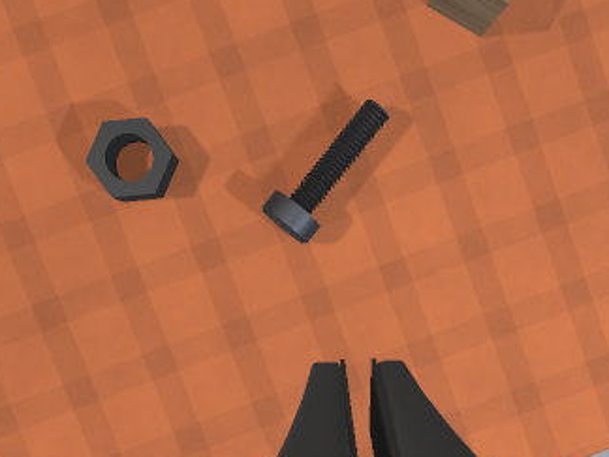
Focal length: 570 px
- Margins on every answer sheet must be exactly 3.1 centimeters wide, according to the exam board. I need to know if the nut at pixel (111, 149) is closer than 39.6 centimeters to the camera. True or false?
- true
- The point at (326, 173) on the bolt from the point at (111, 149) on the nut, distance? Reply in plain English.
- They're about 11.3 centimeters apart.
